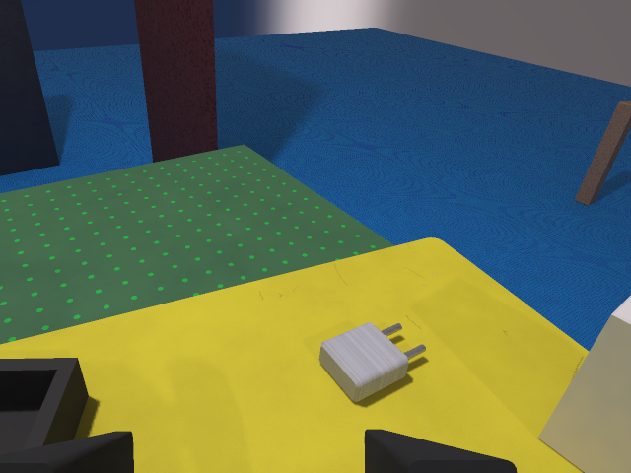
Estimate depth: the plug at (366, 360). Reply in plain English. Looks like 9.4in.
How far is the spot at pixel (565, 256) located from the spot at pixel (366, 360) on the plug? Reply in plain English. The distance is about 65.7in.
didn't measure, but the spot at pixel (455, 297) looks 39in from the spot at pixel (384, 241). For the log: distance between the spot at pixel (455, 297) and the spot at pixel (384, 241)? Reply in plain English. Looks like 2.9in.
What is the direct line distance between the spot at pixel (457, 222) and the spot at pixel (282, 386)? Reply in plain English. About 66.3in apart.
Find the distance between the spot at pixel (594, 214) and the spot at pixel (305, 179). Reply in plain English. Around 47.1in.
